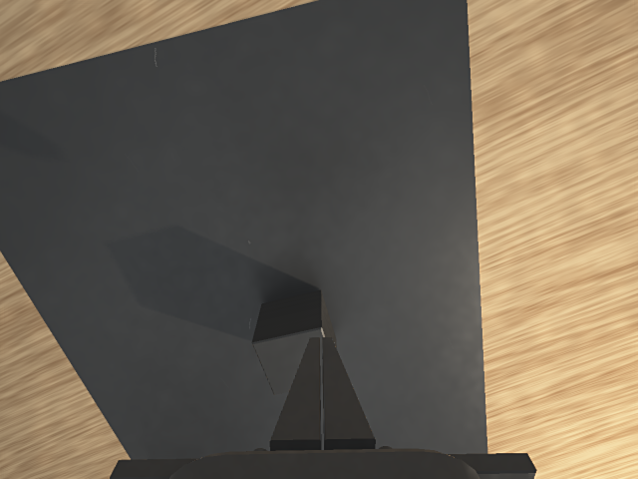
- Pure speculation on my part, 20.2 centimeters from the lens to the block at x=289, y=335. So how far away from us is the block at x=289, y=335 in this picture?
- 19.3 centimeters
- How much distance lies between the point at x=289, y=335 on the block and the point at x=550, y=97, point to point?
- 18.2 centimeters
